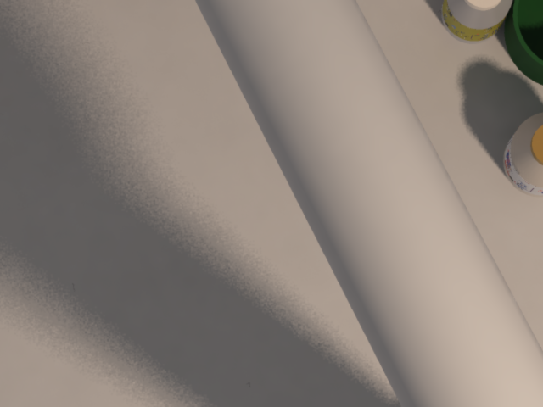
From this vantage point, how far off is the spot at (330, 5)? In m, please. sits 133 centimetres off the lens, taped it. The spot at (330, 5) sits 1.33 m from the camera.
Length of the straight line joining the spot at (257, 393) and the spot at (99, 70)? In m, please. The Euclidean distance from the spot at (257, 393) to the spot at (99, 70) measures 0.22 m.
